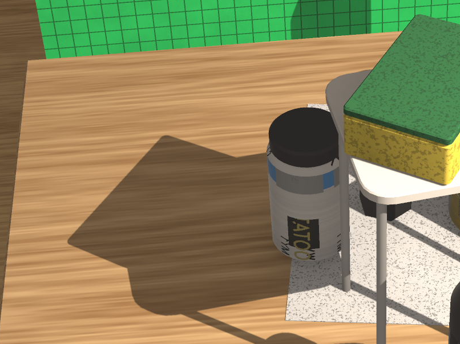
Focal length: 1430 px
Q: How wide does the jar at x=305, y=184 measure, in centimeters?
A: 5.5
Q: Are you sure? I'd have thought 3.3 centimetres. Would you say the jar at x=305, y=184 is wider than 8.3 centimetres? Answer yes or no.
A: no
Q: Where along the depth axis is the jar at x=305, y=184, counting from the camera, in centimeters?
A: 107
